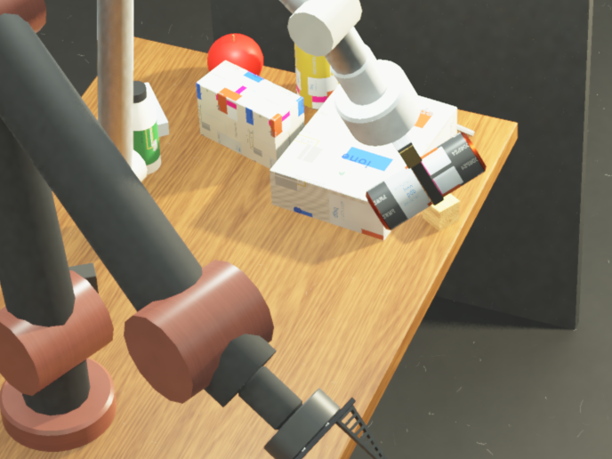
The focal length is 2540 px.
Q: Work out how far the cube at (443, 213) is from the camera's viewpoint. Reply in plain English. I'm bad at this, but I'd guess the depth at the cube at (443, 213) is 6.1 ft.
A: Somewhere near 10.4 ft.
